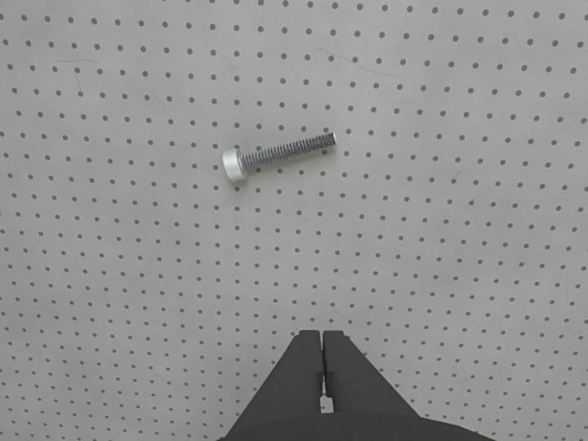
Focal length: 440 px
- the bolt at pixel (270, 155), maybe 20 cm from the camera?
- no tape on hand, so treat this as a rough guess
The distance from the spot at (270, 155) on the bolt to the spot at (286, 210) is 3 cm.
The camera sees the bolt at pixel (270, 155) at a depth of 21 cm.
